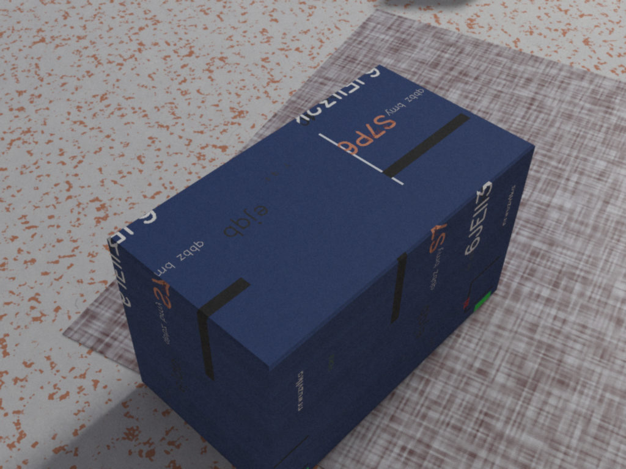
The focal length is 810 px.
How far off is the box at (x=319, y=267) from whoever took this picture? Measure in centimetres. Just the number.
22.5
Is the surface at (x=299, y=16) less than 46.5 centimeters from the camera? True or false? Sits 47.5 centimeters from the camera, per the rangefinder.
False.
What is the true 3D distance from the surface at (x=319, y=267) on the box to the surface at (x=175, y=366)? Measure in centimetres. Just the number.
6.2
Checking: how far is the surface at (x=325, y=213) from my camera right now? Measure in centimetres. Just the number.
25
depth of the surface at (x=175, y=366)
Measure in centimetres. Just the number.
26.1
